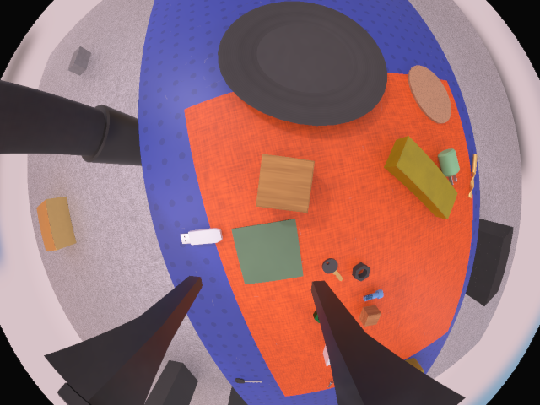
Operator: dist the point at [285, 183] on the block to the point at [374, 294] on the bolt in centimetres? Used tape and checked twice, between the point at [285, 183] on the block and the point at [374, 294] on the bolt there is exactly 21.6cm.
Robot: 21.6cm.
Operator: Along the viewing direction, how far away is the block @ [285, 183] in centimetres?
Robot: Approx. 16.6cm.
